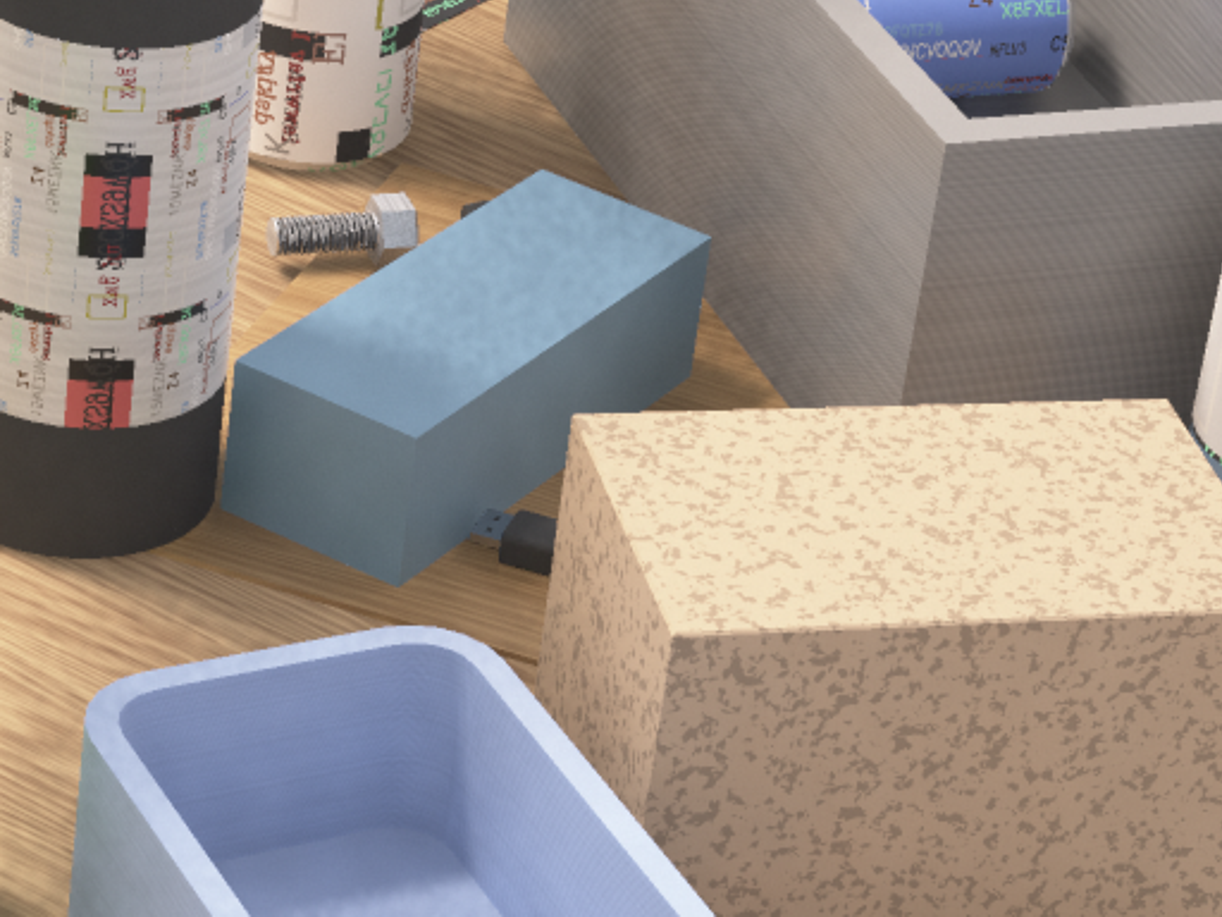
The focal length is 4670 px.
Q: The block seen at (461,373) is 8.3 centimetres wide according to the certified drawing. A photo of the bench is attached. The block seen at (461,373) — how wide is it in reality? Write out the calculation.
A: Physical size ≈ 8.3 cm (your figure)
Answer: 8.3 cm
